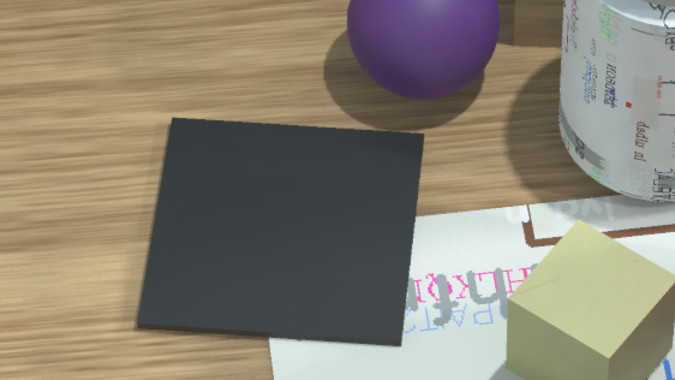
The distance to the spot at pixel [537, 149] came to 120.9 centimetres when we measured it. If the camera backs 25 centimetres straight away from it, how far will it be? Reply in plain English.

Going by the figure you gave, it's 145.9 centimetres.

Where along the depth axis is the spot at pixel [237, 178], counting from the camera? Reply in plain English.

The scene depth at the spot at pixel [237, 178] is 119.9 centimetres.

